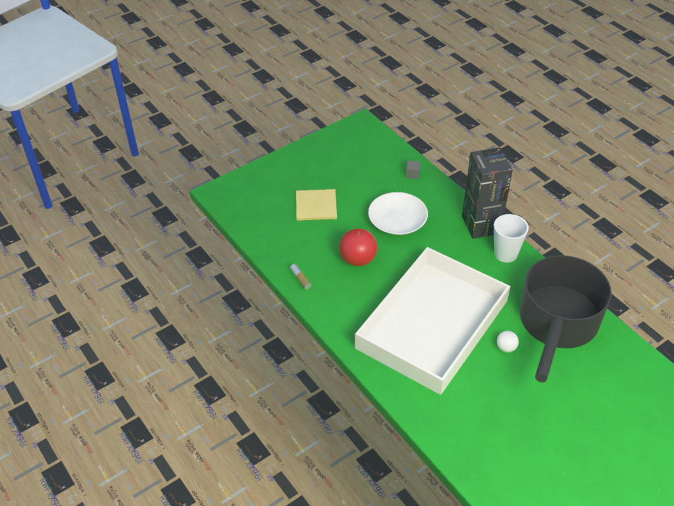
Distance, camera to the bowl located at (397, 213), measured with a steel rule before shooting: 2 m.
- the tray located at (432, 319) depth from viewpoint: 1.79 m
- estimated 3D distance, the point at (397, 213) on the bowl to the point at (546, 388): 0.54 m
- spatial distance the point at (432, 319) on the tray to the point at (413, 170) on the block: 0.43 m
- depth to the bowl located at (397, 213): 2 m
